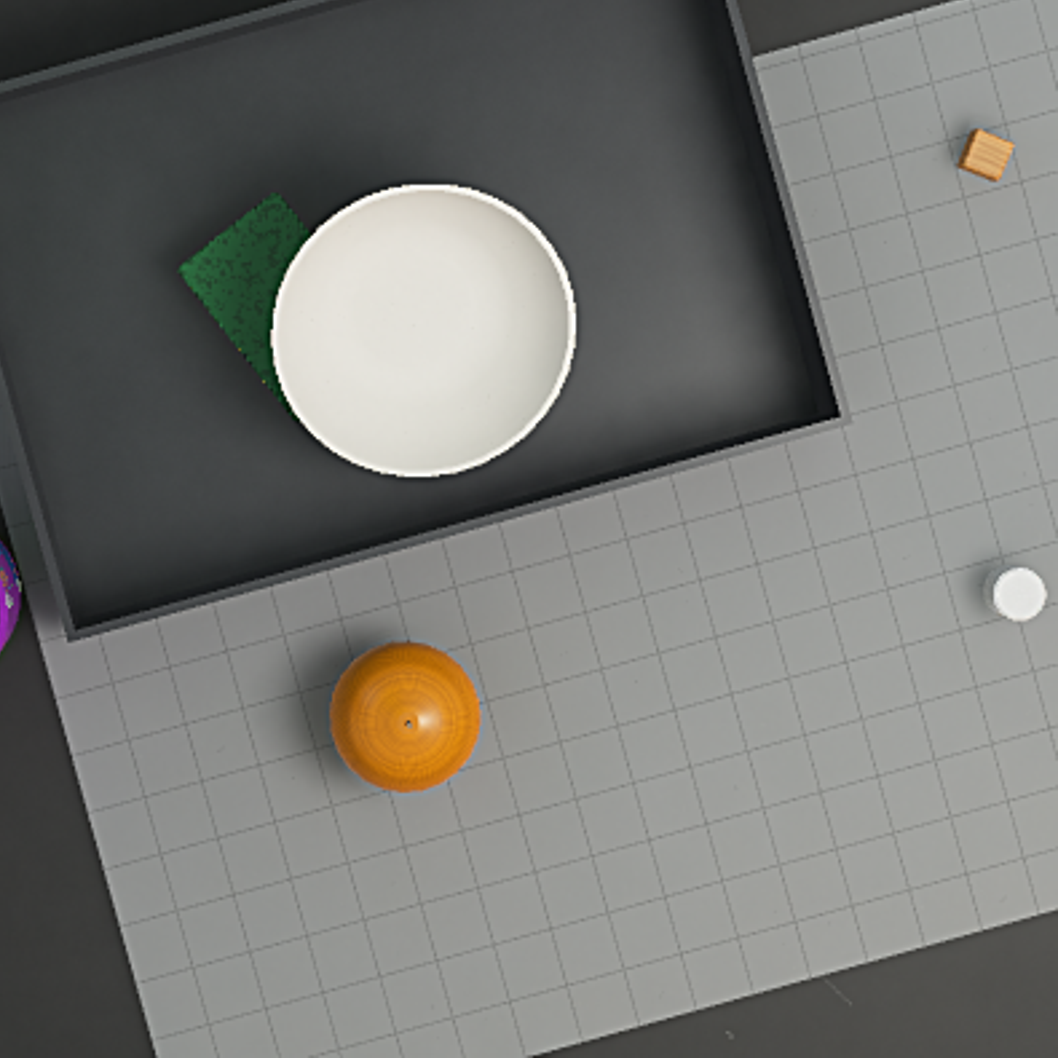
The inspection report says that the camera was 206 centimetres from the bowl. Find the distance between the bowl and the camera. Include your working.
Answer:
Distance ≈ 206.0 cm, as given
No estimate is needed, so the answer is 206.0 cm.
